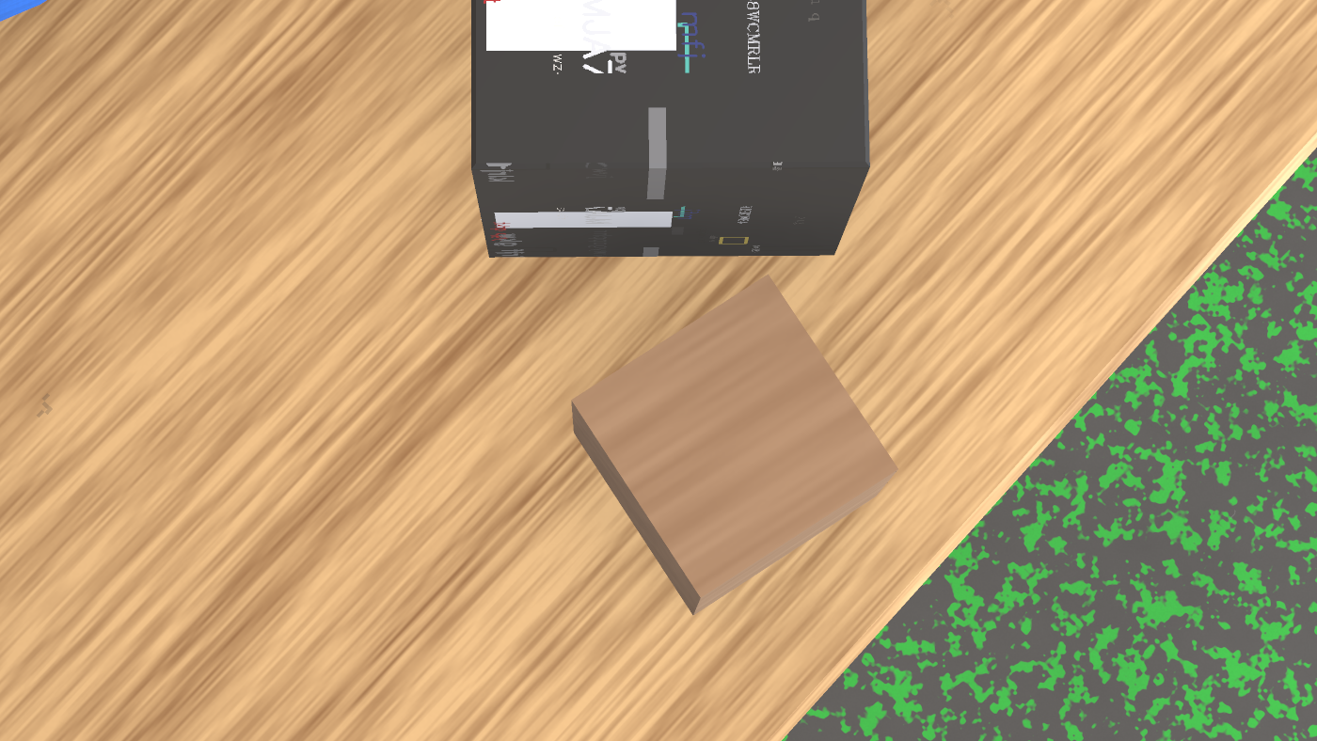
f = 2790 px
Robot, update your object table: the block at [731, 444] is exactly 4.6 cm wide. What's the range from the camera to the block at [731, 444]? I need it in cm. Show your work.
True size = 4.6 cm (your figure)
Endpoints: (625, 512), (835, 375)
Size in the image = √((835 - 625)² + (512 - 375)²) = 251 px
Depth = focal length · true size / size in the image = 2790 · 4.6 / 251 = 51.1 cm
